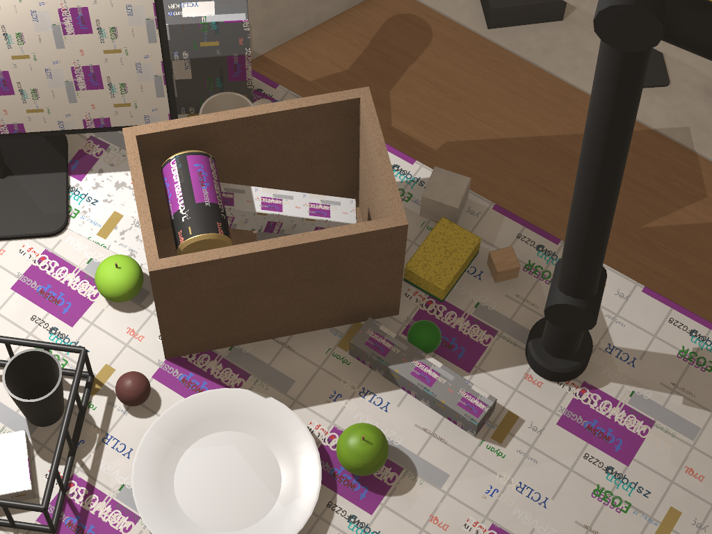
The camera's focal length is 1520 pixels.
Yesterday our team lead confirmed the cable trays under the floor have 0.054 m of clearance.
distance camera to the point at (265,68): 3.25 m.
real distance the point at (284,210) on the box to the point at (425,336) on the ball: 0.23 m.
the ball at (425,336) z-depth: 1.88 m.
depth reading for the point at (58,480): 1.77 m.
